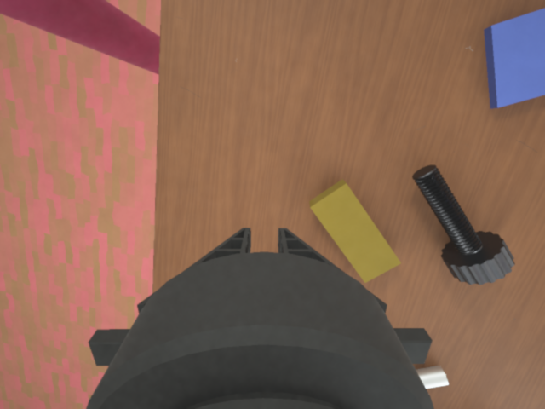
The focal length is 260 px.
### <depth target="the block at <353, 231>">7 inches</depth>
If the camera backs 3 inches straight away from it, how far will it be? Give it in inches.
10 inches

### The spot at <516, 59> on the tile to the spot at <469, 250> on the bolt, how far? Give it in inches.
4 inches

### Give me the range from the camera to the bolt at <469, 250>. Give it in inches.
6 inches

